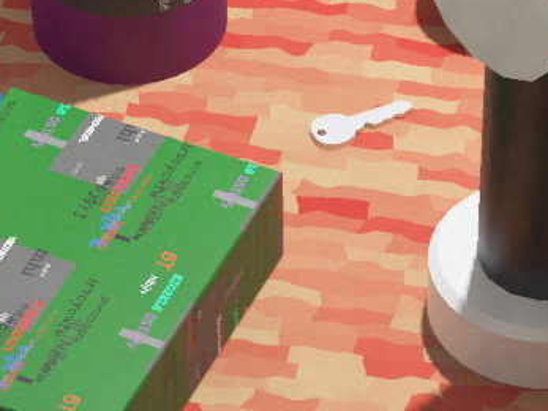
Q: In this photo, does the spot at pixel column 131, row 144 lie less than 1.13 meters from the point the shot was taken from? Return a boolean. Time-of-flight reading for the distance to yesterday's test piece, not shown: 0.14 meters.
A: False.
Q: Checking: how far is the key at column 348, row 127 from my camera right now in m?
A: 1.78 meters.
